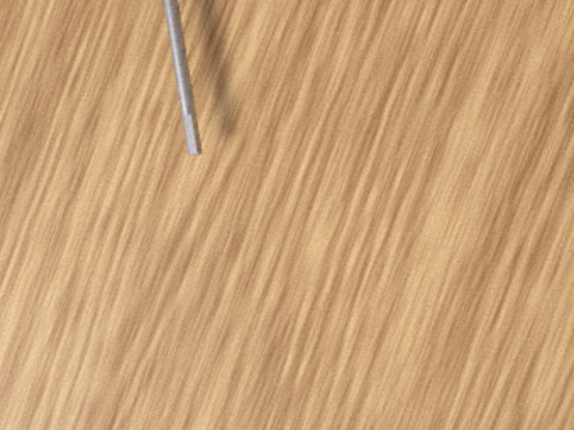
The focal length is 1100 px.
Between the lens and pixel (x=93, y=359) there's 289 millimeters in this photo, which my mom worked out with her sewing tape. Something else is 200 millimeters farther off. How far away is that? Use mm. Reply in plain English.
That would be 489 millimeters.
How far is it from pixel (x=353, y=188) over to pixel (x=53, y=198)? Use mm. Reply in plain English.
Between pixel (x=353, y=188) and pixel (x=53, y=198), the distance is 78 millimeters.
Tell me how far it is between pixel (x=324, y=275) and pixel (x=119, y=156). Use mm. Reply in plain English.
The vector from pixel (x=324, y=275) to pixel (x=119, y=156) has a length of 61 millimeters.
